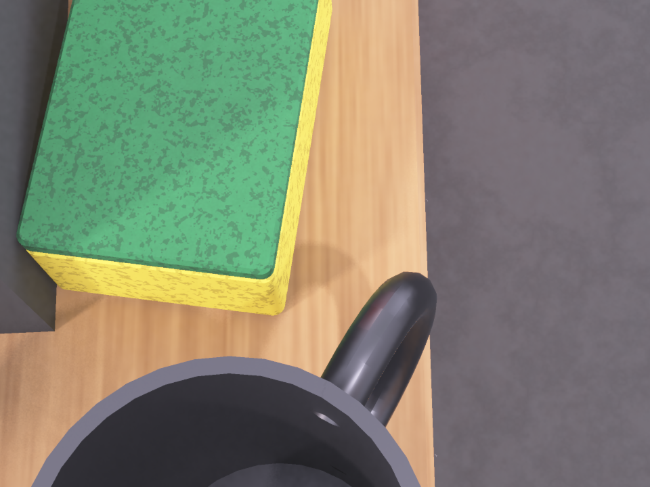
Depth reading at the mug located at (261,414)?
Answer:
23.5 centimetres.
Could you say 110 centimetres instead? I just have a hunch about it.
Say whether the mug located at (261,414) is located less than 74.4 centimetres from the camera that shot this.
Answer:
Yes.
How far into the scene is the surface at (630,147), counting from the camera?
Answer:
117.5 centimetres.
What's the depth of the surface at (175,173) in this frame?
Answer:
28.8 centimetres.
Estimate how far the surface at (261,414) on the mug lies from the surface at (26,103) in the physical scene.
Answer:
11.5 centimetres.
